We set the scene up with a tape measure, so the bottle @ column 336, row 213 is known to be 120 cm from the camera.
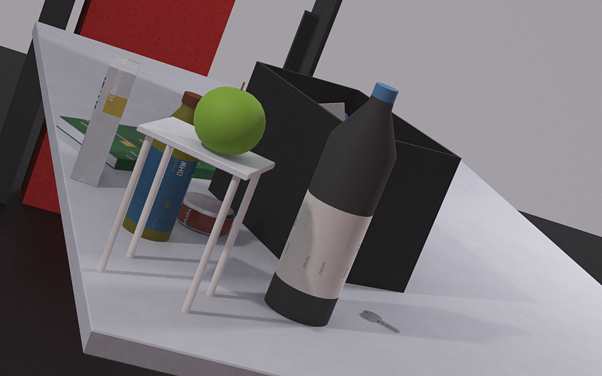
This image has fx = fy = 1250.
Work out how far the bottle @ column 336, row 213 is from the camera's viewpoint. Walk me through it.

Distance from the camera = 120.0 cm (as stated)
No estimate is needed, so the answer is 120.0 cm.
